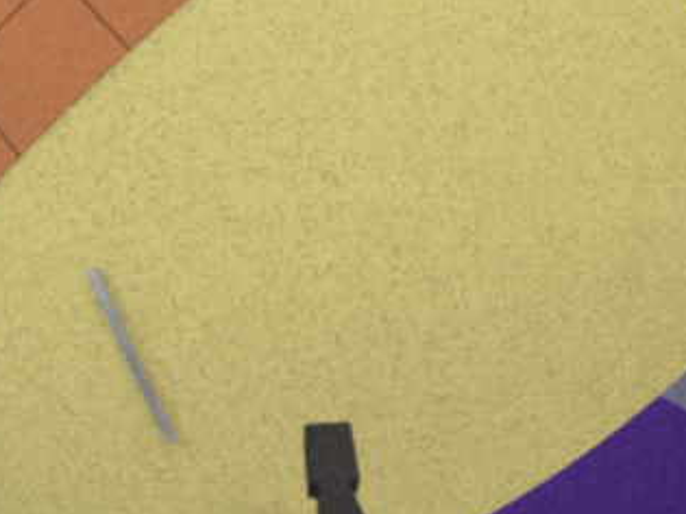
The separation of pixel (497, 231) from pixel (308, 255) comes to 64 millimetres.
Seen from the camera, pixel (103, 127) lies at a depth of 146 millimetres.
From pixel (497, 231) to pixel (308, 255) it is 64 millimetres.
